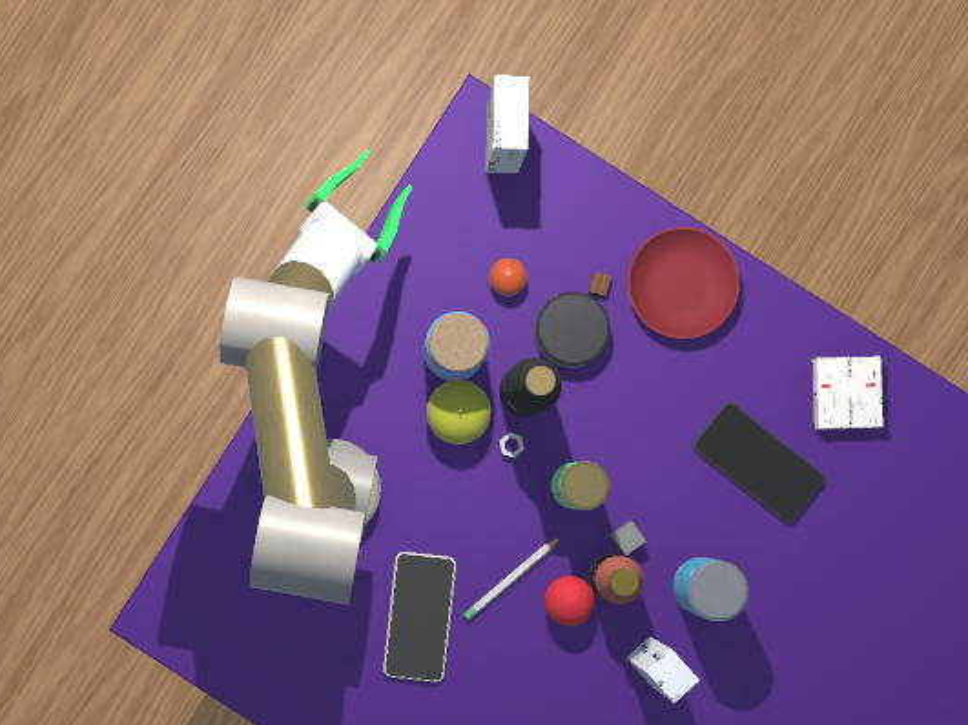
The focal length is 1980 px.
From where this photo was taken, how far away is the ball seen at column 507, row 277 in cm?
224
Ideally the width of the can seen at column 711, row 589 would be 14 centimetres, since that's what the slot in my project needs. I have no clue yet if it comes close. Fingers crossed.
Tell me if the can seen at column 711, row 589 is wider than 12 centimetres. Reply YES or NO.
NO
